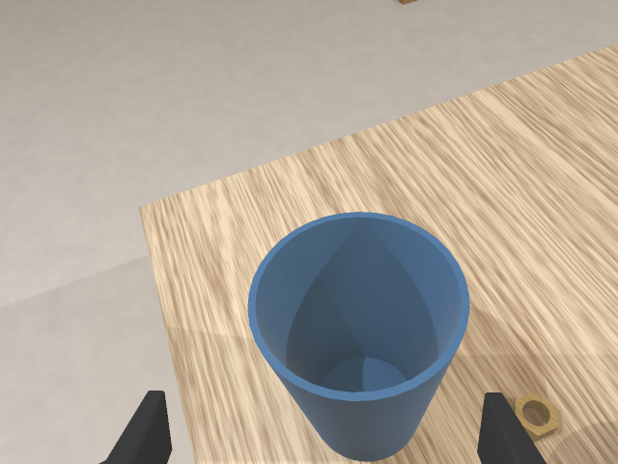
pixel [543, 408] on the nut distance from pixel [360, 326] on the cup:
3.9 in
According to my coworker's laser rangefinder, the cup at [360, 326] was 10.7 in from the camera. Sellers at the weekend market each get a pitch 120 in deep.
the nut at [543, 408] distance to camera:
10.3 in
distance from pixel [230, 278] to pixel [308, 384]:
7 in
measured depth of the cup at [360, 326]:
10.7 in
